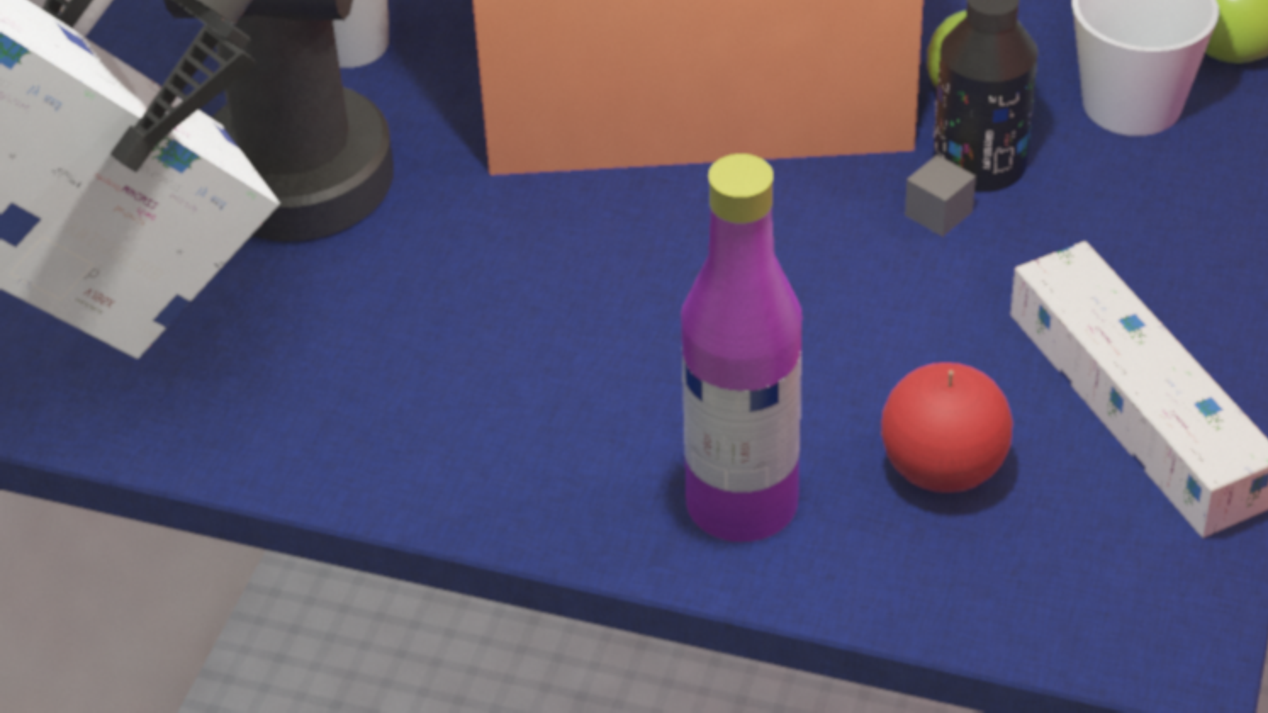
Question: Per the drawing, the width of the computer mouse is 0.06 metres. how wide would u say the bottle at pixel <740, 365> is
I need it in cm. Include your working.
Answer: Depth ≈ 126.4 cm
Edges: (683, 348), (800, 348)
Apparent size = 800 − 683 = 117 px
Focal length ≈ 2550 px
Actual size = depth × apparent size ÷ focal length = 126.4 × 117 ÷ 2550 = 5.8 cm
